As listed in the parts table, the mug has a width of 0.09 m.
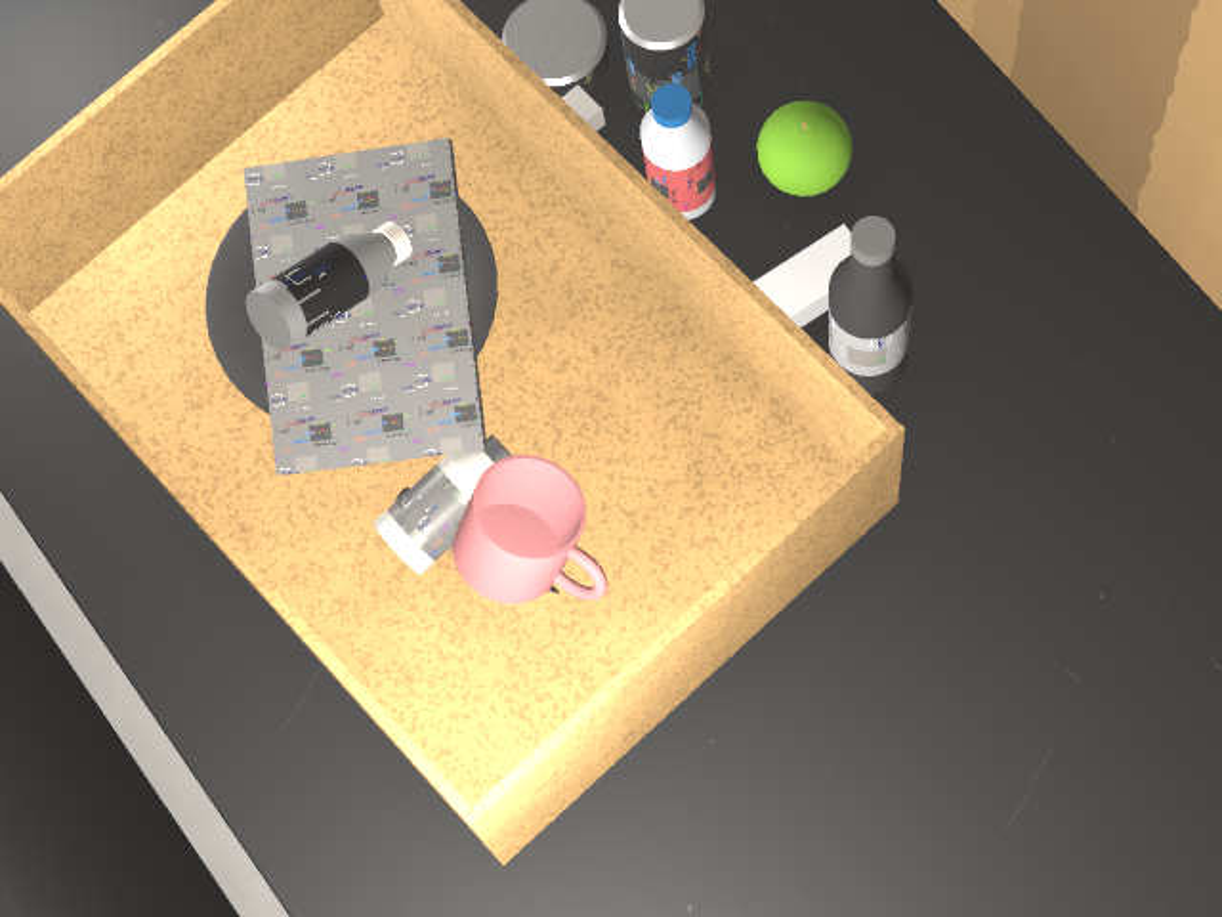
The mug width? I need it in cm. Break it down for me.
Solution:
Physical size = 9.0 cm (your figure)
There's nothing to calculate: the width is 9.0 cm.
